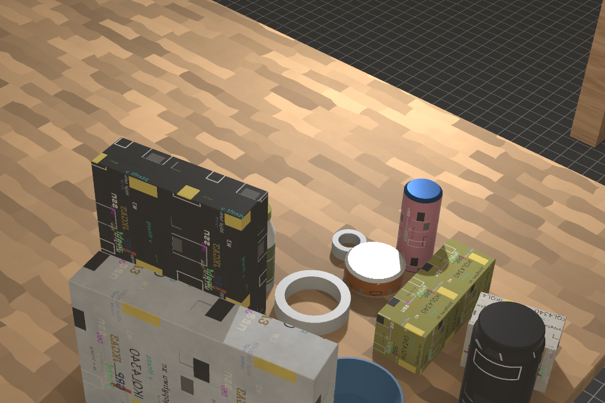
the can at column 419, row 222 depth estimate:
1373 mm.
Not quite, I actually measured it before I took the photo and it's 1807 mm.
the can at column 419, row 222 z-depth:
1807 mm.
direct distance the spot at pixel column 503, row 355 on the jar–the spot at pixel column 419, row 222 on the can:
376 mm.
